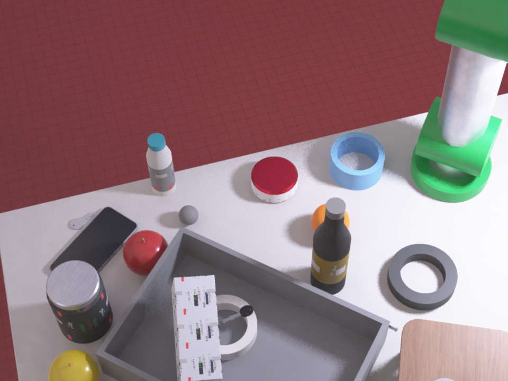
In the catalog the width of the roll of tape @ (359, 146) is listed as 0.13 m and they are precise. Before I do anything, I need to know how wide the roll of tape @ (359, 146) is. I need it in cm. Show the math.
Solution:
Real span = 13.0 cm (from the question)
Answer: 13.0 cm
